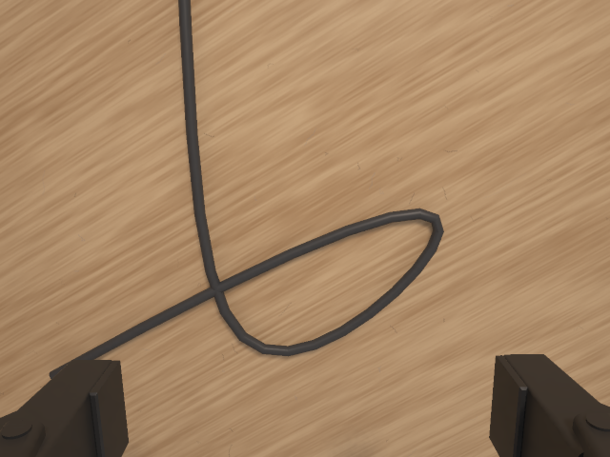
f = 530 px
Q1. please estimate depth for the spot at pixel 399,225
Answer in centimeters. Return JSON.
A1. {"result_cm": 22.8}

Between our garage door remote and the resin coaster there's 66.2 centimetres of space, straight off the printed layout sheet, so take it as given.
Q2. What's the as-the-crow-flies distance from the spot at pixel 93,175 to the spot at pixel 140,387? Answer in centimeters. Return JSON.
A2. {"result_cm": 10}

